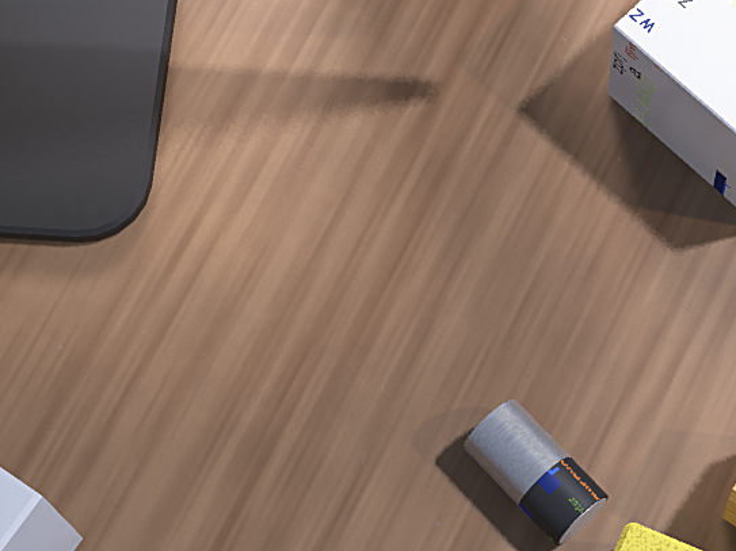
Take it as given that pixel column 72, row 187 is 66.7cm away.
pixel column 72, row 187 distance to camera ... 66.7cm
